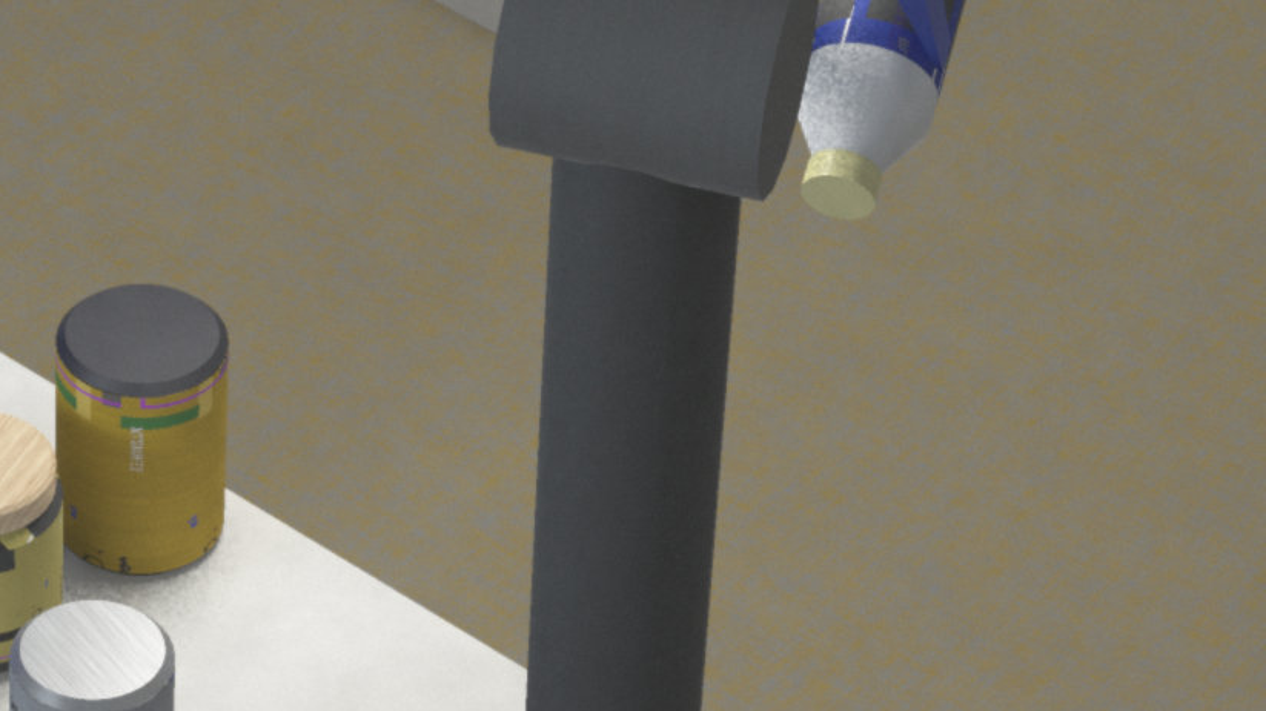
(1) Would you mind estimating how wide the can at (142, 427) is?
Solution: Roughly 0.07m
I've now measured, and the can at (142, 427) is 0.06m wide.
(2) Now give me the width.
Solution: 0.06m
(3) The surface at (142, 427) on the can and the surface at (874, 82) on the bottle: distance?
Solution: Roughly 0.3m
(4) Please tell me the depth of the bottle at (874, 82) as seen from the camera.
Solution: Roughly 1.98m
